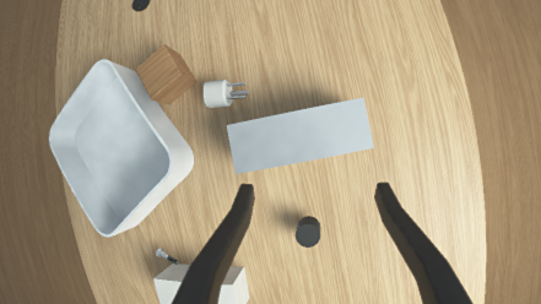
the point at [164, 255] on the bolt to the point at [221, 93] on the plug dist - 0.191 m
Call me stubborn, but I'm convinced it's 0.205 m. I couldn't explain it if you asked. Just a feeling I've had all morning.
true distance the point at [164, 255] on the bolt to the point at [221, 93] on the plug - 0.191 m
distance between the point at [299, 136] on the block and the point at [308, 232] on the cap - 0.089 m
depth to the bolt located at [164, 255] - 0.294 m
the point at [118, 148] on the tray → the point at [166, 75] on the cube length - 0.12 m
